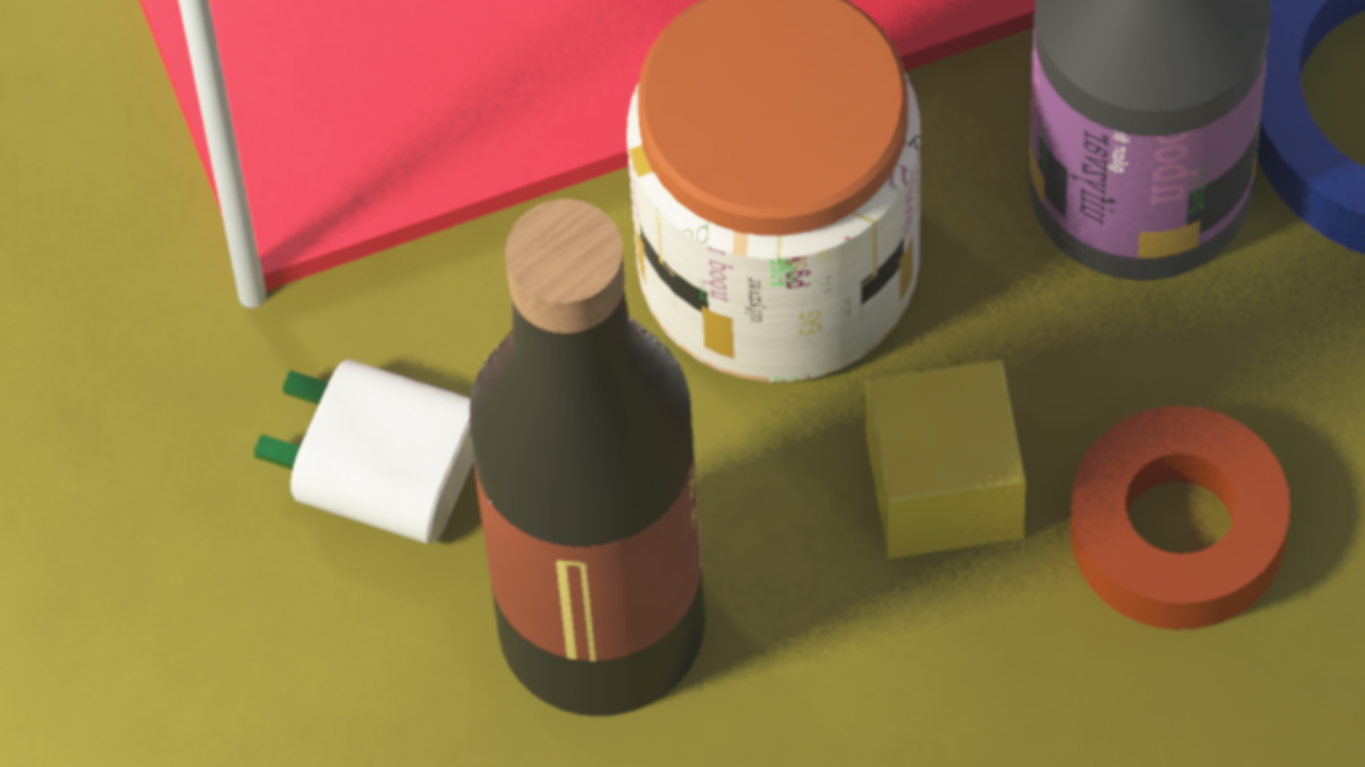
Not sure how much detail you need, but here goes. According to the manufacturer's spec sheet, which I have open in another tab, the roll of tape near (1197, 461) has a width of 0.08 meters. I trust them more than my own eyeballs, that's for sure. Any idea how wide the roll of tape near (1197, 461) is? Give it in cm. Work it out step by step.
Actual size = 8.0 cm (given)
Answer: 8.0 cm
